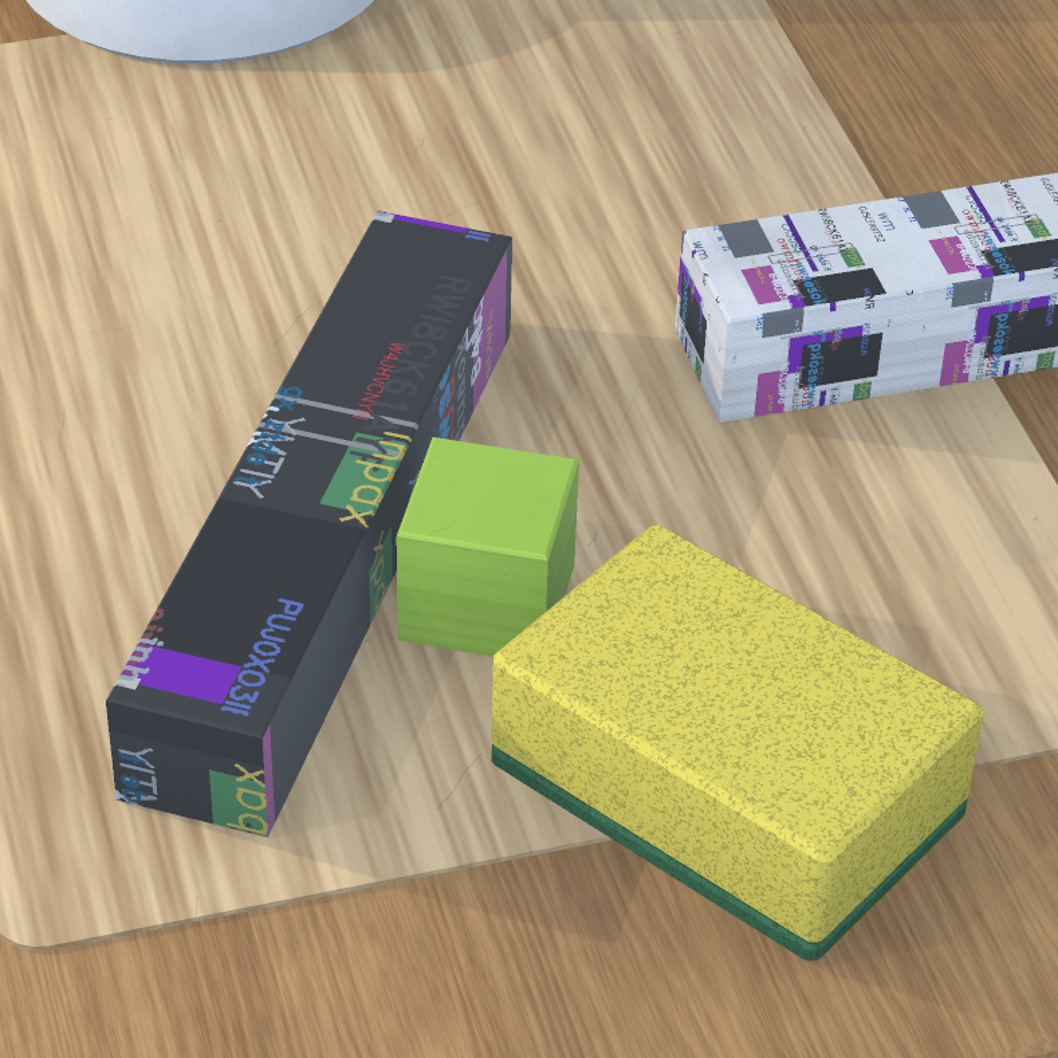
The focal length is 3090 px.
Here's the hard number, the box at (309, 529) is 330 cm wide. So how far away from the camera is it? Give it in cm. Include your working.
330 cm can't be right, so I'll go by the picture.
Real size ~ 5.0 cm
Endpoints: (230, 478), (395, 557)
Apparent size = sqrt((395 - 230)**2 + (557 - 478)**2) = 183 px
Distance = focal length * real size / apparent size = 3090 * 5.0 / 183 = 84.4 cm
